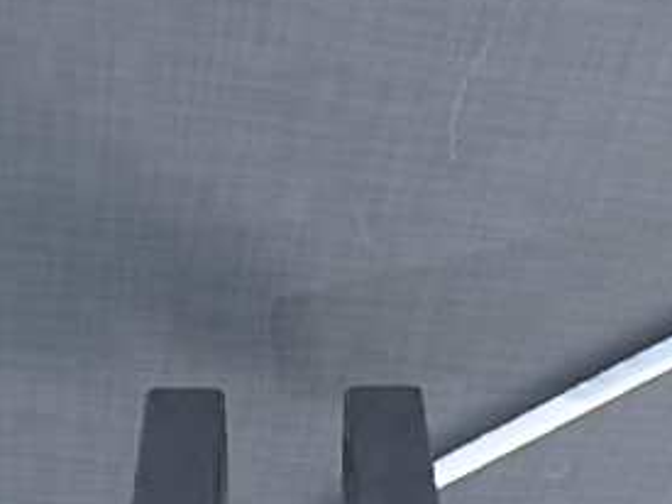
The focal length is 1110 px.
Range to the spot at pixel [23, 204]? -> ~0.125 meters
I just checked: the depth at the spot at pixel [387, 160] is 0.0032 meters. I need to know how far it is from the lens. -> Roughly 0.124 meters. The 0.0032 meters figure must have the wrong number or unit.
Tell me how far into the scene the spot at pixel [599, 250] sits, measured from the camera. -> ~0.134 meters
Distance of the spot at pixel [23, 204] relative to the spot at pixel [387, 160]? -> ~0.042 meters
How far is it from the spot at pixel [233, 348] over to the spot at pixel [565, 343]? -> ~0.042 meters
